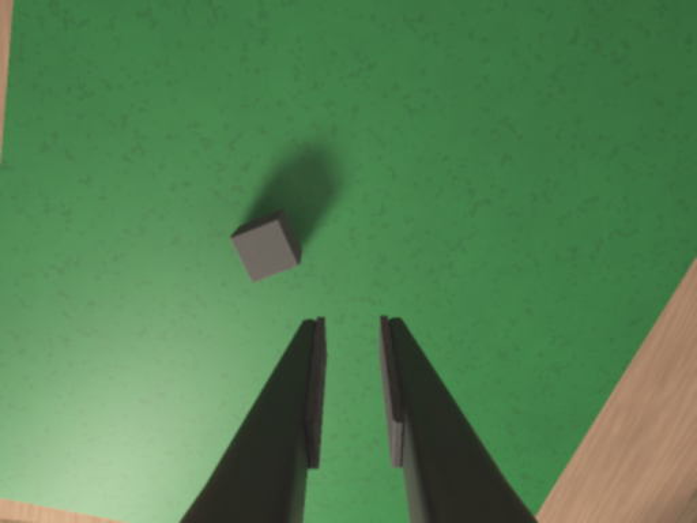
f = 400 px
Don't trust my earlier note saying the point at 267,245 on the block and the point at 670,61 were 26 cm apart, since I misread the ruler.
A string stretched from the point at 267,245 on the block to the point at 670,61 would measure 25 cm.
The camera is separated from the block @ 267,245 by 22.1 cm.
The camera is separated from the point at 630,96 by 23.4 cm.
